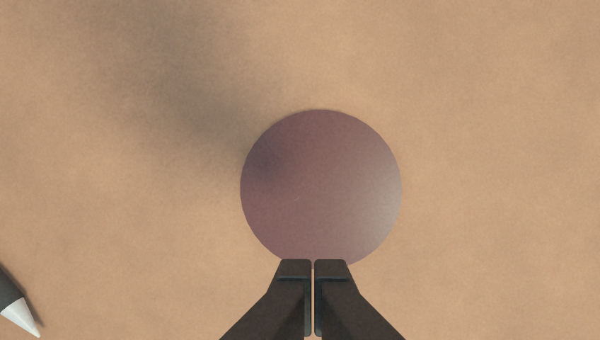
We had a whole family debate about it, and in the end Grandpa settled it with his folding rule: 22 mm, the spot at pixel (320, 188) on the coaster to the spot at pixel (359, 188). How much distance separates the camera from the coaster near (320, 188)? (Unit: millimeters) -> About 215 mm
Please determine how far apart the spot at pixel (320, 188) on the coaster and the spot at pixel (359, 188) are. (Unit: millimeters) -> 22 mm
